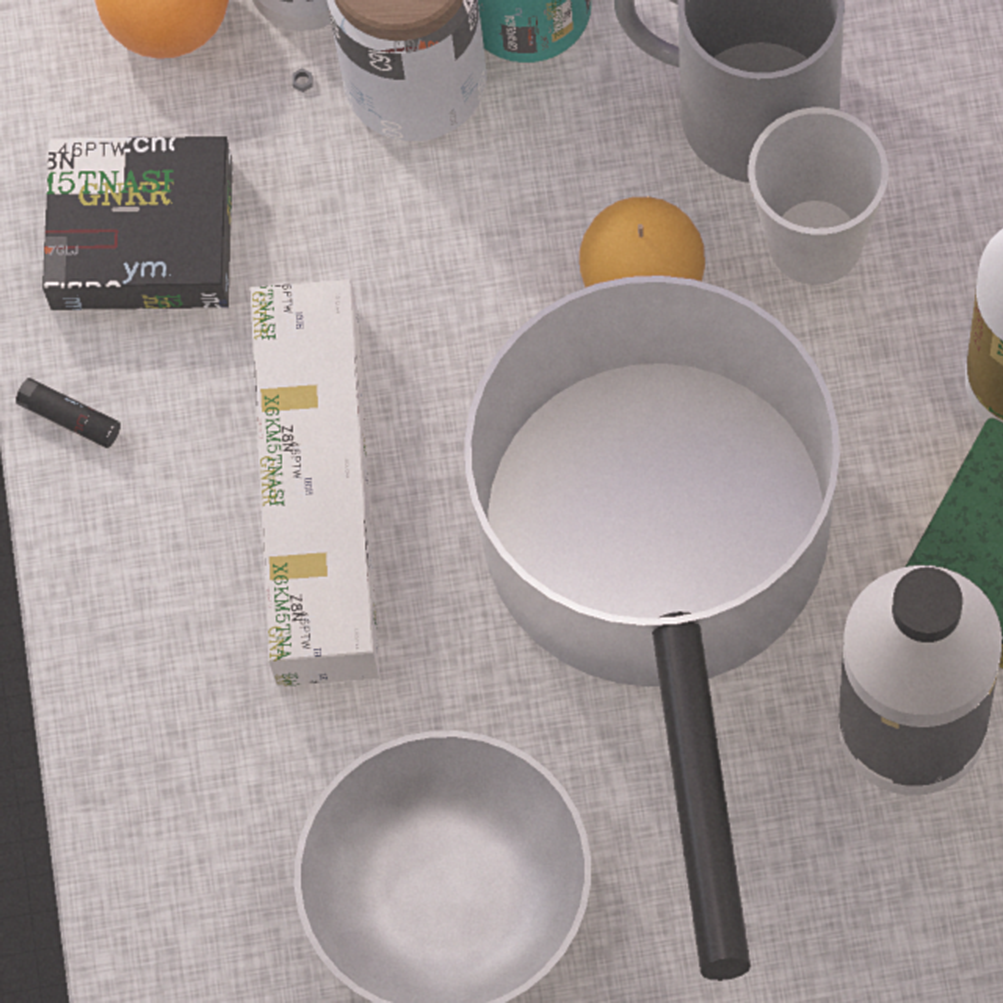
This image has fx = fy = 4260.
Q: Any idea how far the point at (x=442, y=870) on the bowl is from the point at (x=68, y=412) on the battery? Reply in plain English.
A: Just about 0.29 meters.
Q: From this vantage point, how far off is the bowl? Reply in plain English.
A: Maybe 1.95 meters.
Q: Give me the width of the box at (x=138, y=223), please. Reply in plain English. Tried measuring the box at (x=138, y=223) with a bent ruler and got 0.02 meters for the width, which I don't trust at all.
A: About 0.09 meters across.
